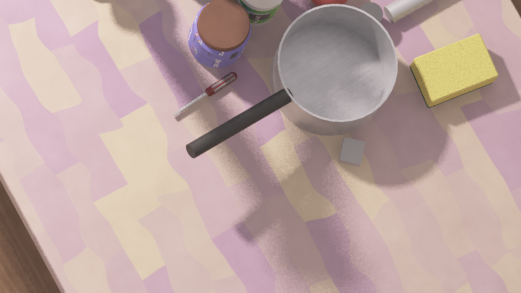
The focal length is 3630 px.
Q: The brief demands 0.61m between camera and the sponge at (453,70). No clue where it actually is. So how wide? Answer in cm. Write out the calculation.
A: Depth ≈ 514.6 cm
Endpoints: (444, 47), (463, 94)
Span in the image = √((463 - 444)² + (94 - 47)²) = 51 px
True span = depth · span in the image / focal length = 514.6 · 51 / 3630 = 7.2 cm
